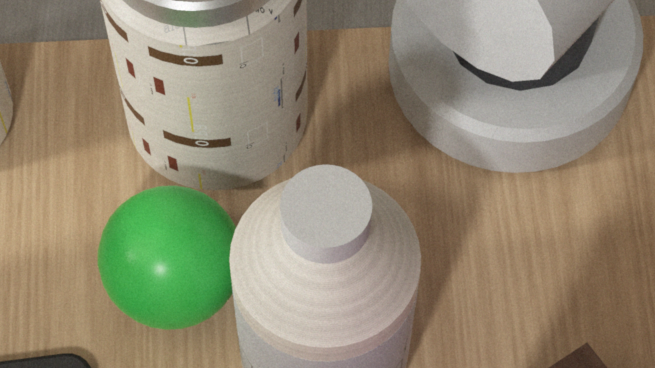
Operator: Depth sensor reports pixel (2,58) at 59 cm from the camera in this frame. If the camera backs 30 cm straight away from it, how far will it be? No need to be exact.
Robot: 89 cm
